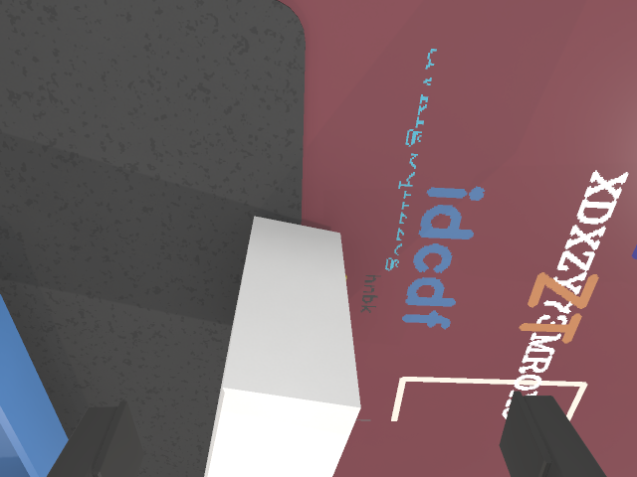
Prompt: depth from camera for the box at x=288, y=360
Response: 0.139 m

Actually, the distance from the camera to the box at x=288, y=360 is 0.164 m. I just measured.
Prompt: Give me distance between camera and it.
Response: 0.164 m

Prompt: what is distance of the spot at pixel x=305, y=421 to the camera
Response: 0.155 m

